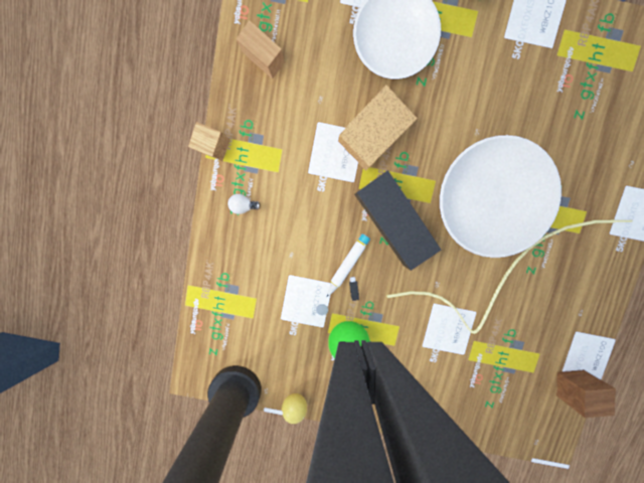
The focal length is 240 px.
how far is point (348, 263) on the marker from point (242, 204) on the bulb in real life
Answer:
7 inches
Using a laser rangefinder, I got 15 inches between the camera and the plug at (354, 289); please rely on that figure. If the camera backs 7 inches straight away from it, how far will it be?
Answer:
22 inches
